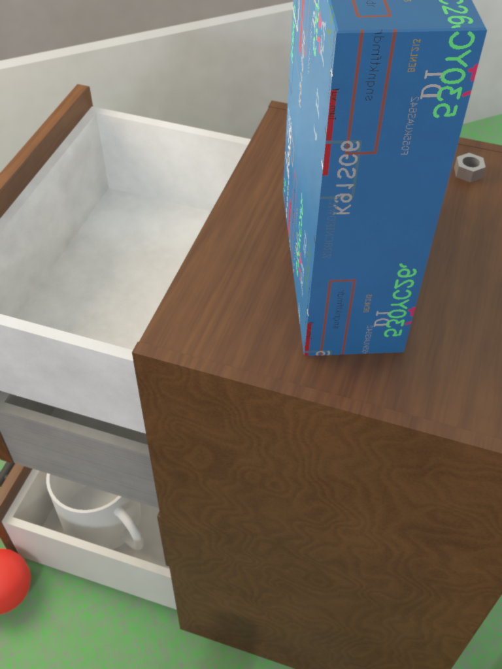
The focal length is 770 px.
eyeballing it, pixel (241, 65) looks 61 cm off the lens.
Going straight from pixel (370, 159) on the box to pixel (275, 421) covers 17.9 cm.
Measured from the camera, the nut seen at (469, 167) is 55.6 cm away.
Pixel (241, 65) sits 112.9 cm from the camera.
